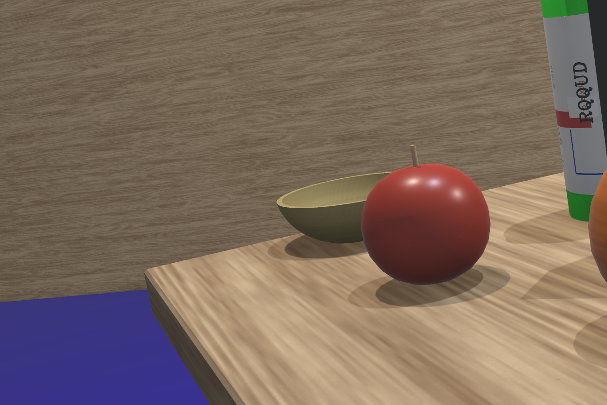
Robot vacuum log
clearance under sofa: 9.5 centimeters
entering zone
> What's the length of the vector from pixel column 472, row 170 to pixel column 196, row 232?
Roughly 109.8 centimeters.
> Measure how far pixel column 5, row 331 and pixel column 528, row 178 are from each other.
Roughly 198.4 centimeters.
